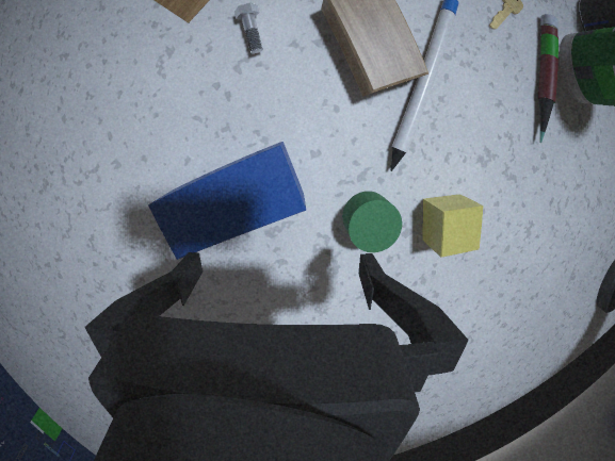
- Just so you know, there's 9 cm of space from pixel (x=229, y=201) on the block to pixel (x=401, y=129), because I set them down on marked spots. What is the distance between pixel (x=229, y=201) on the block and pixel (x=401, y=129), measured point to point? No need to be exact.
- 9 cm
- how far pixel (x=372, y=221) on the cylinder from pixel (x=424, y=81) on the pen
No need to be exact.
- 8 cm
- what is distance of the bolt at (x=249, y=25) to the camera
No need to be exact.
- 11 cm
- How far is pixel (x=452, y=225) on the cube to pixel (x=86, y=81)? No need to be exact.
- 22 cm
